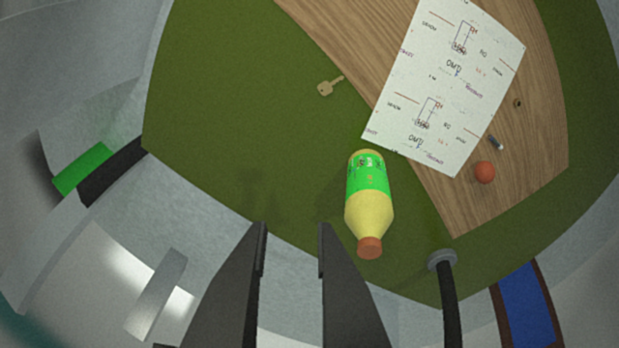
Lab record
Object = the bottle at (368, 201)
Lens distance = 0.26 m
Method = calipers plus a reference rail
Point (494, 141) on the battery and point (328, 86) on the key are 0.306 m apart.
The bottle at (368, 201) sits 0.26 m from the camera.
